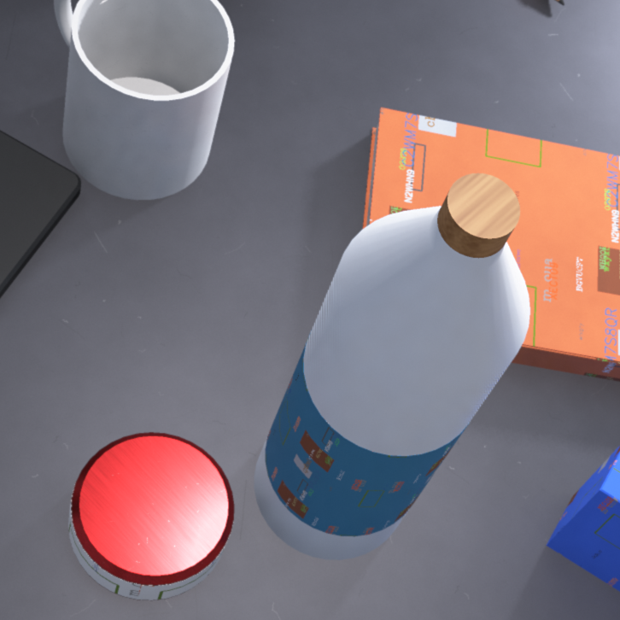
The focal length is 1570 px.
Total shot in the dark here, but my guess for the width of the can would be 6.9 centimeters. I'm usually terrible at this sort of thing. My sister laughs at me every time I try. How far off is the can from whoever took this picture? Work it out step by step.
Physical span ≈ 8.4 cm
Endpoints: (75, 484), (224, 547)
Span in the image = sqrt((224 - 75)^2 + (547 - 484)^2) = 162 px
Distance from the camera = focal length * physical span / span in the image = 1570 * 8.4 / 162 = 81.4 cm
